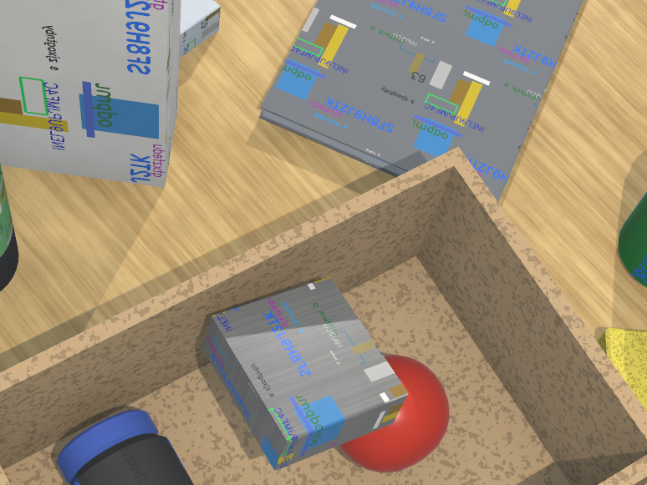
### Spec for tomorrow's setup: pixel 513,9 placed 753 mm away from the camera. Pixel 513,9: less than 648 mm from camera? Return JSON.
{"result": false}

